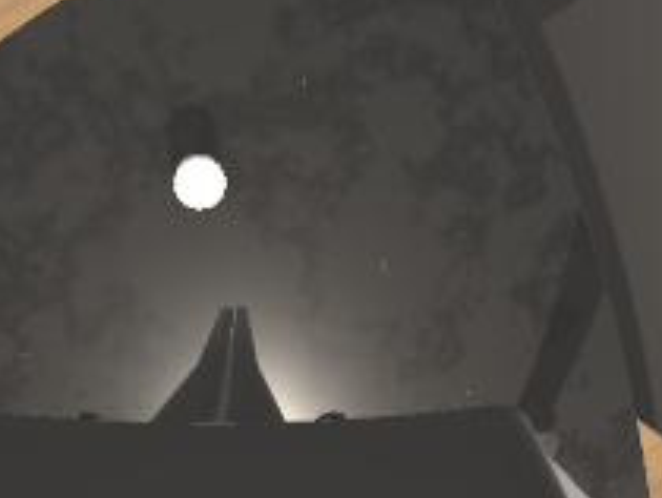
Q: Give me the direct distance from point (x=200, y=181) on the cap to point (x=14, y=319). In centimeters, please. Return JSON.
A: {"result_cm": 17.9}
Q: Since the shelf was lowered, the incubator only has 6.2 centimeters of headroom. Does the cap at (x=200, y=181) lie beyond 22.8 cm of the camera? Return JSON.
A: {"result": true}
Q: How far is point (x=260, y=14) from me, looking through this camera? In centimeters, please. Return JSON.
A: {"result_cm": 34.3}
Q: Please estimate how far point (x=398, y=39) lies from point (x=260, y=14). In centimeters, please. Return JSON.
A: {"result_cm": 10.1}
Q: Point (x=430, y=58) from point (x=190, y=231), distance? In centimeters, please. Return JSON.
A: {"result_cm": 21.3}
